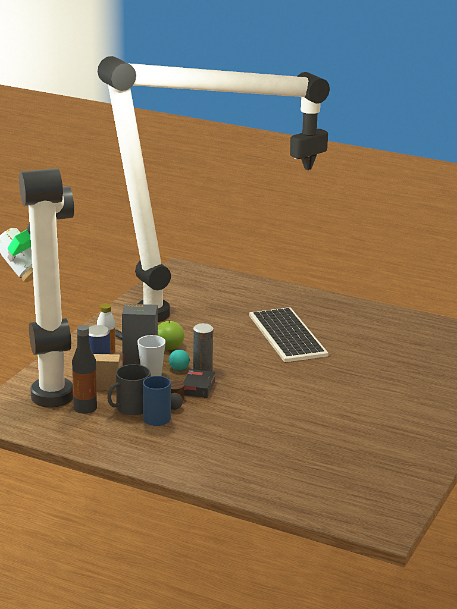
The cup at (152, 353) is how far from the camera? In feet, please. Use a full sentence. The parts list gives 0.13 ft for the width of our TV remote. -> The scene depth at the cup at (152, 353) is 11.8 ft.
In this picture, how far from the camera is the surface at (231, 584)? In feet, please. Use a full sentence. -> The surface at (231, 584) is at a depth of 14.1 ft.
